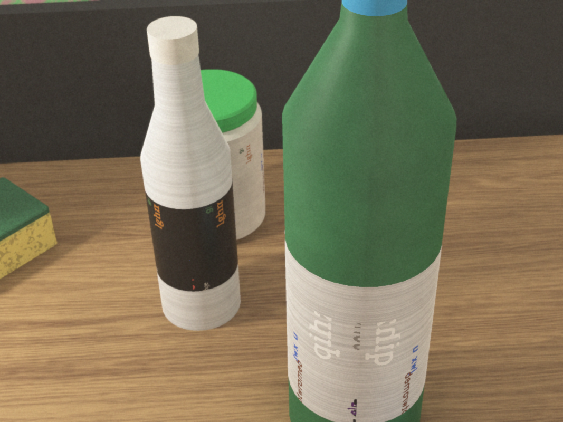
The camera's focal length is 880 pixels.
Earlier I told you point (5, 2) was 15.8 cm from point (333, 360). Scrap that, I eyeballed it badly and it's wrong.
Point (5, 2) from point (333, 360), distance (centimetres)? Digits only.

267.3

